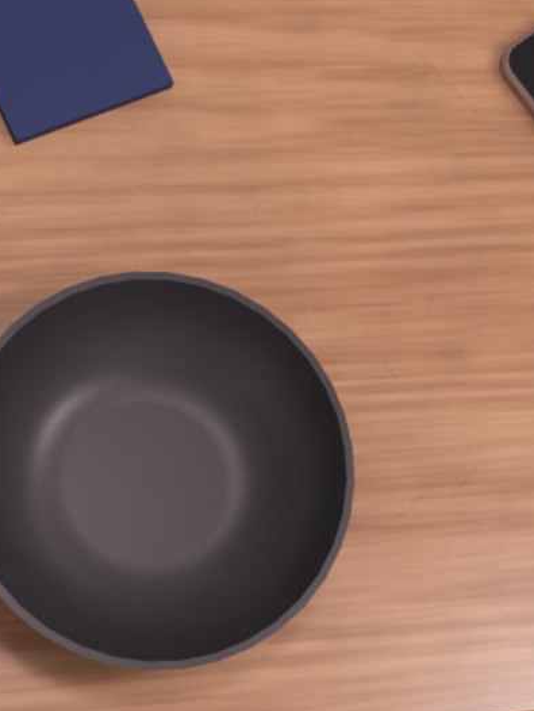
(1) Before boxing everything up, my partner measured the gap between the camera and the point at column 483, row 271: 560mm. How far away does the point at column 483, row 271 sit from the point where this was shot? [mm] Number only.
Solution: 560
